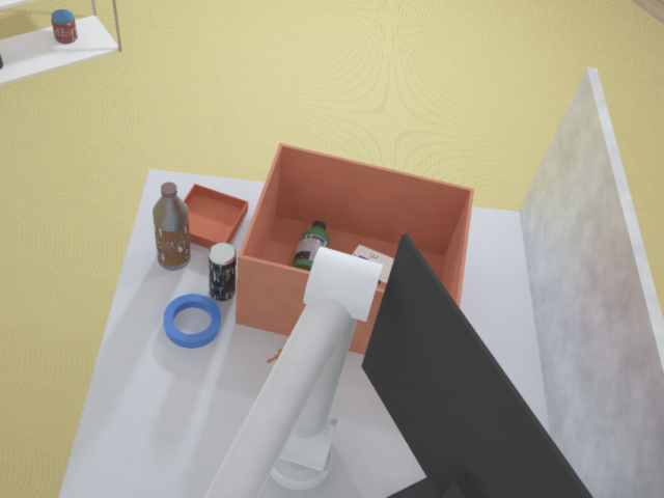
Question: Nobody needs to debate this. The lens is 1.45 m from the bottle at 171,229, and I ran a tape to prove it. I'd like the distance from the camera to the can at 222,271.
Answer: About 1.44 m.

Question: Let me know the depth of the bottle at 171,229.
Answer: 1.45 m.

